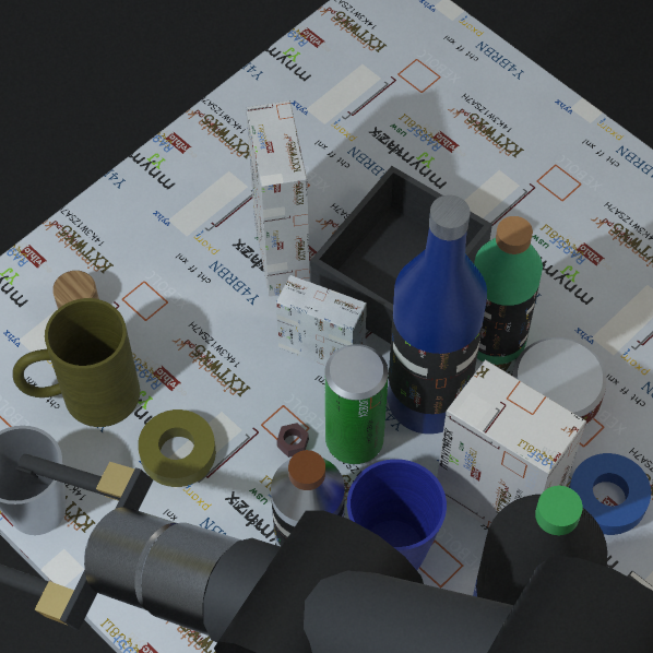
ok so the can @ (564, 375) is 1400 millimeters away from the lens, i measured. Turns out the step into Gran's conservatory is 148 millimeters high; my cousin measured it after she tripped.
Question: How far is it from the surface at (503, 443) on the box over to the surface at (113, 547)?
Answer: 324 millimeters

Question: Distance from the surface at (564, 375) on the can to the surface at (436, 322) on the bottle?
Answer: 203 millimeters

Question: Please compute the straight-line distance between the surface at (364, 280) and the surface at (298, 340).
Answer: 104 millimeters

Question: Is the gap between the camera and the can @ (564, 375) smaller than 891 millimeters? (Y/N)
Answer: N

